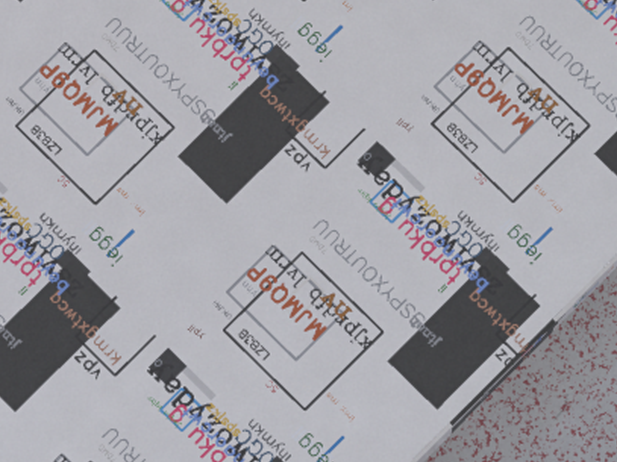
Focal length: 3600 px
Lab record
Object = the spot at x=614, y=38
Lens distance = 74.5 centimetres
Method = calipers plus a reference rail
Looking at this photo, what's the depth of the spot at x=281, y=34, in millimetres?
approximately 746 millimeters
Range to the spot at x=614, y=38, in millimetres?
745 millimeters
